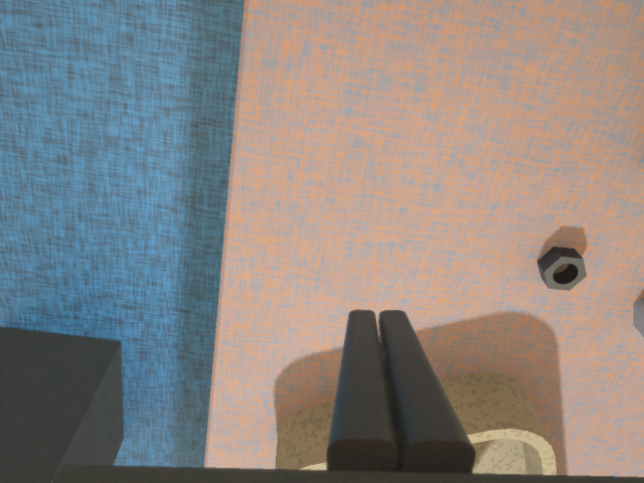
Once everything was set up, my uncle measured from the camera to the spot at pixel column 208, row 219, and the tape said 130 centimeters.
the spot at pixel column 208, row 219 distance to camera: 130 centimeters
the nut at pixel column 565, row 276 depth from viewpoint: 27 centimeters
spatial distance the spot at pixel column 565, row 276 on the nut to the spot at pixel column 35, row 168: 127 centimeters
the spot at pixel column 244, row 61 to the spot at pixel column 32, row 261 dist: 136 centimeters
